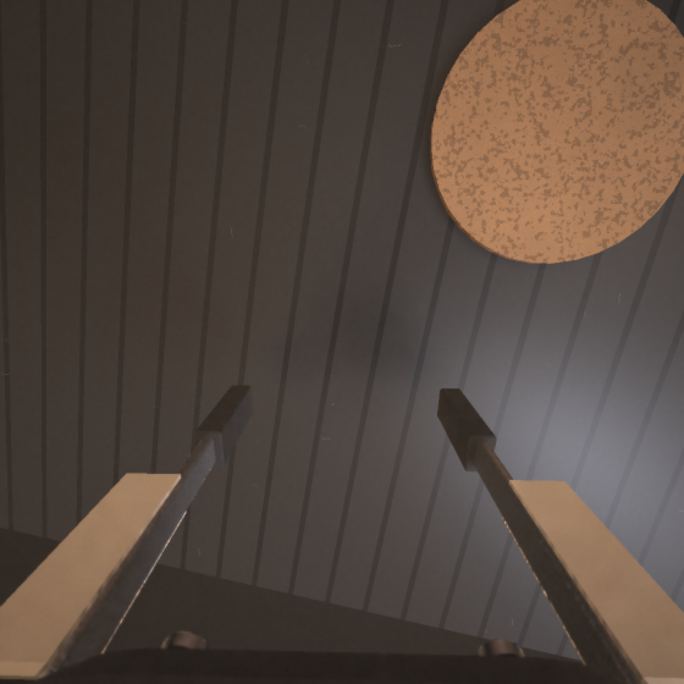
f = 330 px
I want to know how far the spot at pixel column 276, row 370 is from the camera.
~0.166 metres

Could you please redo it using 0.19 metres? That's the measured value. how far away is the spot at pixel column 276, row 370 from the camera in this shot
0.19 metres

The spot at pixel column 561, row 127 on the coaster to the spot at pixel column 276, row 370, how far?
~0.184 metres

